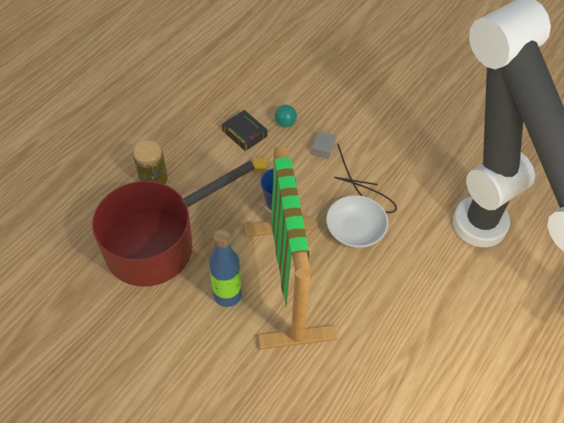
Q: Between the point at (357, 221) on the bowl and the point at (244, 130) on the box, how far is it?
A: 0.36 metres
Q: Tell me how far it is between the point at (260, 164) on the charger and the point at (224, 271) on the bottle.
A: 0.39 metres
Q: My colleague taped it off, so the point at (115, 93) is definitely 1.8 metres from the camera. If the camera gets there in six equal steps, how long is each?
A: 0.3 metres
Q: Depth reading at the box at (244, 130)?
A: 1.7 metres
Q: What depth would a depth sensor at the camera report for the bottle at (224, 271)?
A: 1.34 metres
